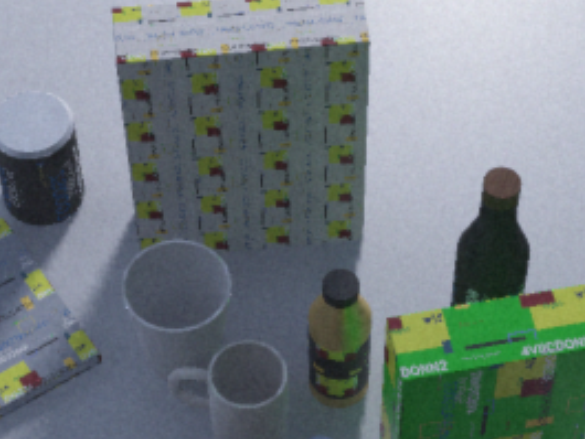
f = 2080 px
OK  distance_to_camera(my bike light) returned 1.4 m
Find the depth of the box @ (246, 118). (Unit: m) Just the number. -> 1.71
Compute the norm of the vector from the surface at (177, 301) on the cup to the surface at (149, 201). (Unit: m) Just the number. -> 0.09
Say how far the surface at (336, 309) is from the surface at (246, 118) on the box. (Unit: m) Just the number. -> 0.18
